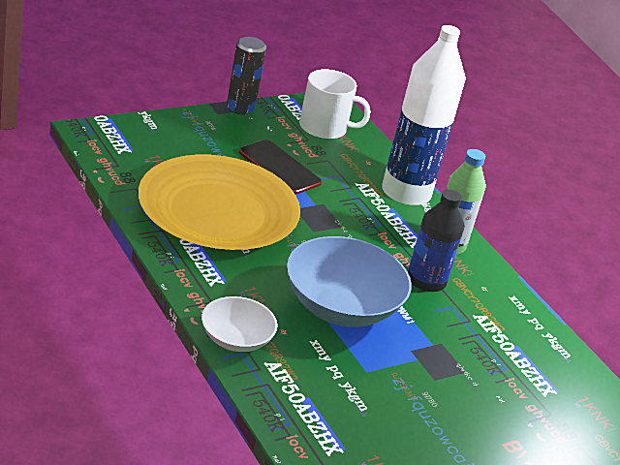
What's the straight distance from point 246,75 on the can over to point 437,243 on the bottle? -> 0.53 metres
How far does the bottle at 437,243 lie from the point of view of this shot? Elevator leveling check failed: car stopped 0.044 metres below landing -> 1.96 metres
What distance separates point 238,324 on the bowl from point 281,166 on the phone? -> 0.43 metres
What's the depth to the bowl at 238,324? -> 1.86 metres
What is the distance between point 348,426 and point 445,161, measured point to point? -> 2.48 metres
